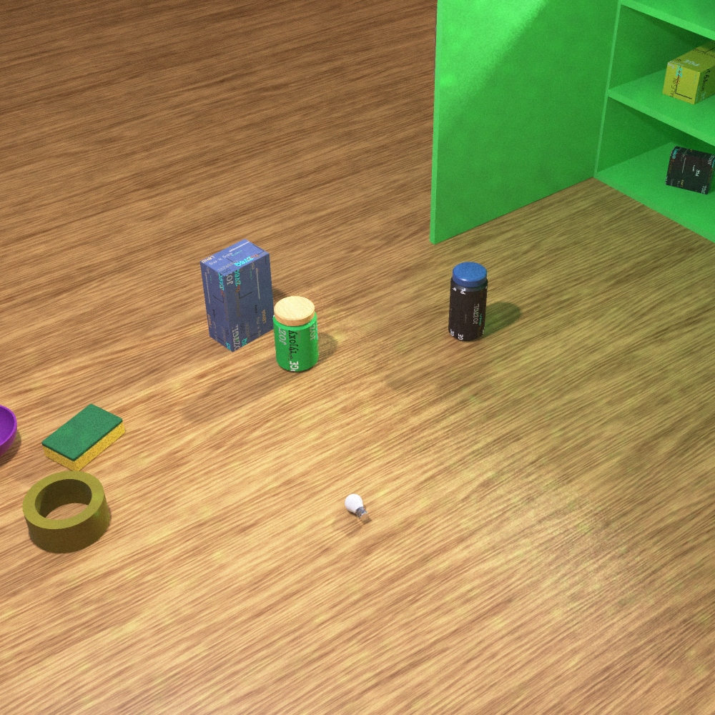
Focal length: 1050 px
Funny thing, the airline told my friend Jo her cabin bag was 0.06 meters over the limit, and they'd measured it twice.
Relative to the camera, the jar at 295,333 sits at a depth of 1.65 meters.
